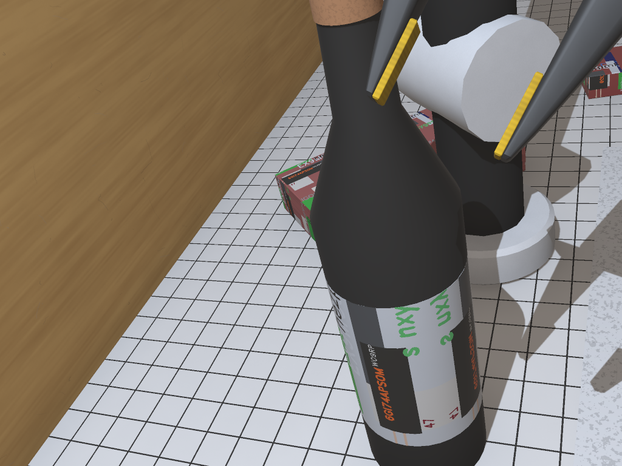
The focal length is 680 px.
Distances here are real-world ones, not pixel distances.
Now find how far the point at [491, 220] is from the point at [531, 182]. About 13.7 centimeters.
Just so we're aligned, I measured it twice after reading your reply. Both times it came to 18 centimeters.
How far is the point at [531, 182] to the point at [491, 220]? 18 centimeters.
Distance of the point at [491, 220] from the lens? About 69.9 centimeters.
